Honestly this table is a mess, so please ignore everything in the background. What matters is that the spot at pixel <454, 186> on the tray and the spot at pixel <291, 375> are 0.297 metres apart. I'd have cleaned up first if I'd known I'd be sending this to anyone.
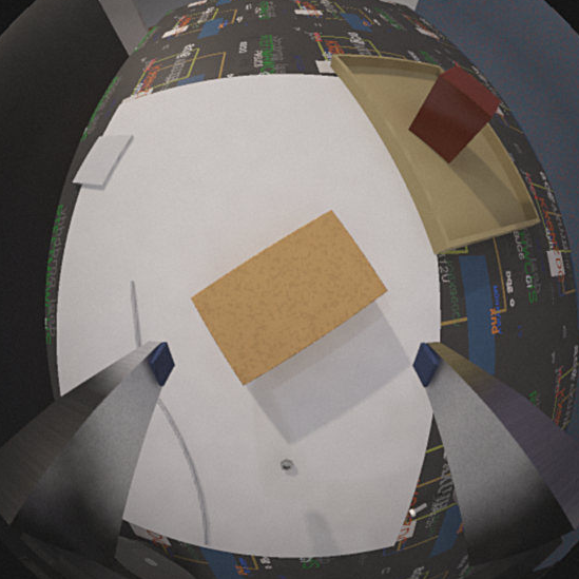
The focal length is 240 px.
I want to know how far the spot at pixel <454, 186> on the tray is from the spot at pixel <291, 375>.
0.297 metres
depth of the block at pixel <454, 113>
around 0.171 metres
